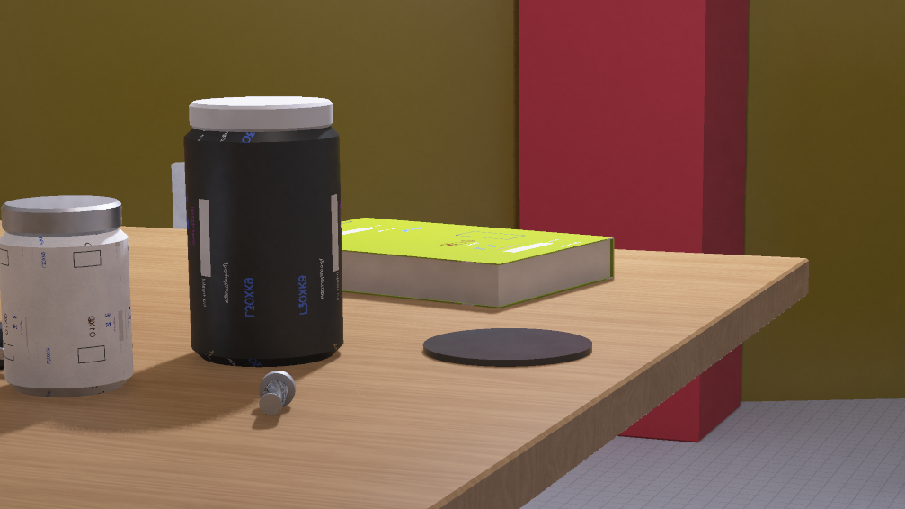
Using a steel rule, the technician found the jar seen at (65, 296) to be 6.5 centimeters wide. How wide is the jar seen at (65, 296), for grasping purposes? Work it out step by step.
True span ≈ 6.5 cm (as stated)
There's nothing to calculate: the width is 6.5 cm.
